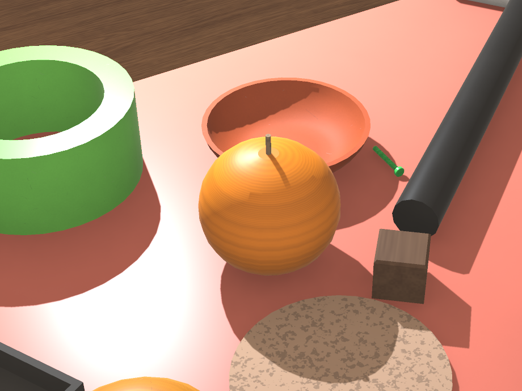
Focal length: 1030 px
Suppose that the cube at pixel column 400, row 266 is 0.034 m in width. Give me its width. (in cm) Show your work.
Actual span = 3.4 cm (from the question)
There's nothing to calculate: the width is 3.4 cm.
